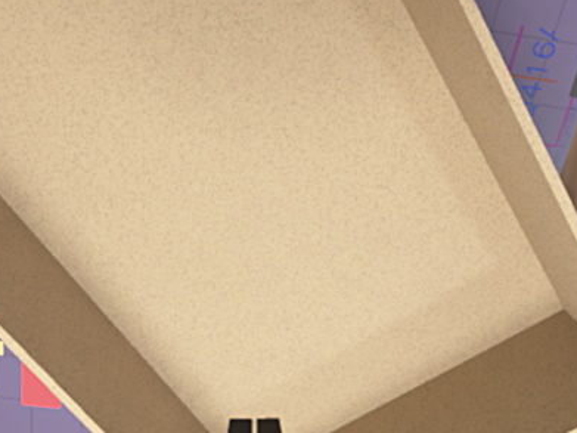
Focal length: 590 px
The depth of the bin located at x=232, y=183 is 304 mm.
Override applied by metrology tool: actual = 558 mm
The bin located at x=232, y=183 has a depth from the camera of 558 mm.
